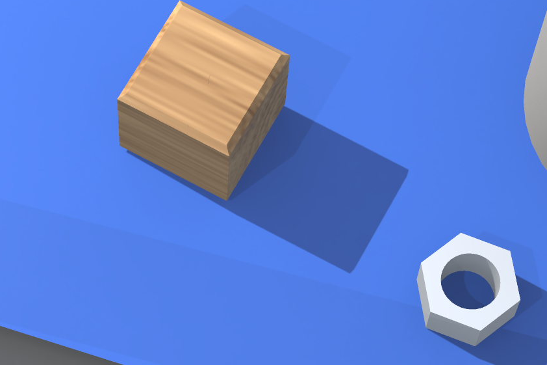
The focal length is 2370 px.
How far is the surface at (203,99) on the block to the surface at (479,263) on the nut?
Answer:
69mm
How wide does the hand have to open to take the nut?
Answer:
22mm
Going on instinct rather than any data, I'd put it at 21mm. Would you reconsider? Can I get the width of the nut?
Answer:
22mm
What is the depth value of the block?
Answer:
498mm
